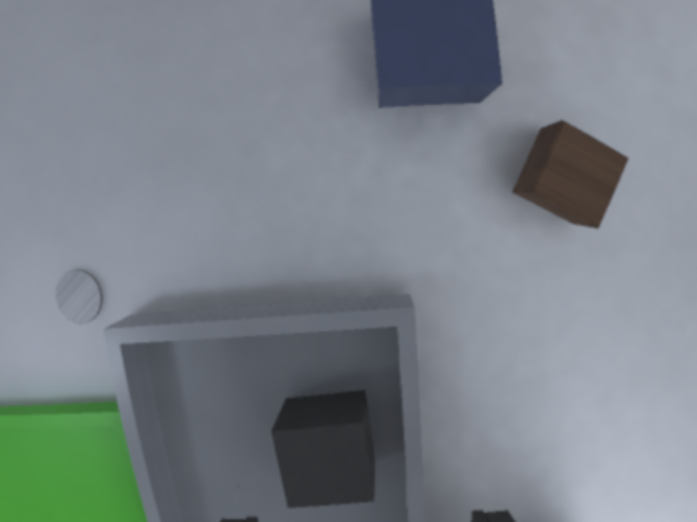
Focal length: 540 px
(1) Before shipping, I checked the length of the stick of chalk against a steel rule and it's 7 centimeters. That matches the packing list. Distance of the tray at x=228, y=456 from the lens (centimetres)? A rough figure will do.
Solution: 19
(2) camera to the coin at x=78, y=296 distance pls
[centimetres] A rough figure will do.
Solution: 19
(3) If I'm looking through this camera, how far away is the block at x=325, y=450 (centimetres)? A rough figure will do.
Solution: 16
